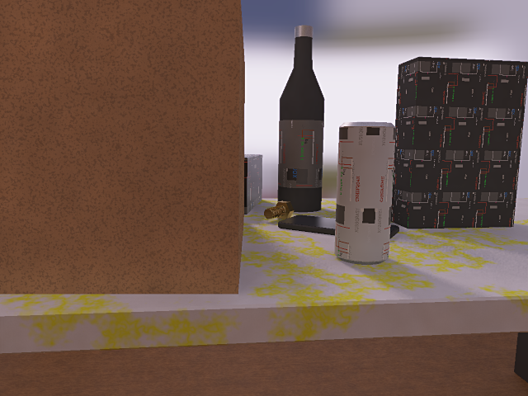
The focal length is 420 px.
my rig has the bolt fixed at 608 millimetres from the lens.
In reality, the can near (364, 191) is 51 millimetres wide.
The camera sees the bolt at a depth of 608 millimetres.
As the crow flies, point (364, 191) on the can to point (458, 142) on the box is 252 millimetres.
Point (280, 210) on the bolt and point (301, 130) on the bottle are 145 millimetres apart.
